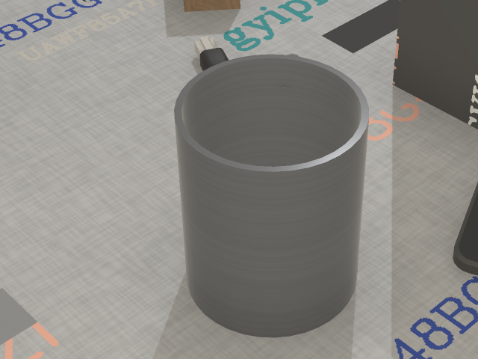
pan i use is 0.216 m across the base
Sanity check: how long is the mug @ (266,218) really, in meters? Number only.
0.12

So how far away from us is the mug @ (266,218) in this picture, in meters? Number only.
0.401

